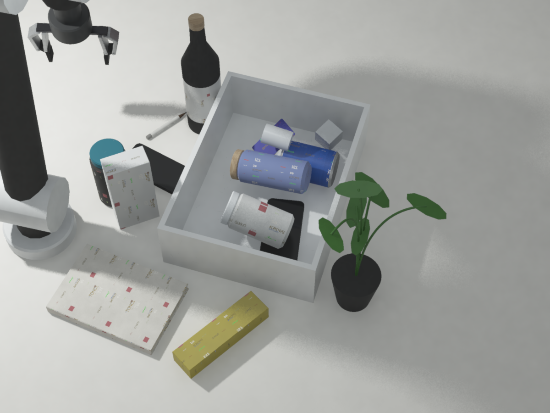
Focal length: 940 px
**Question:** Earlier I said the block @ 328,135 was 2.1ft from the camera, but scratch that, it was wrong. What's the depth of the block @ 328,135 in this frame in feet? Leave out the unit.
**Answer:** 6.1

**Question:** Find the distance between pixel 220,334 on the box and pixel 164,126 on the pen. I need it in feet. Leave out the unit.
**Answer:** 1.7

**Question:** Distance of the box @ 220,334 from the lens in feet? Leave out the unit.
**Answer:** 5.5

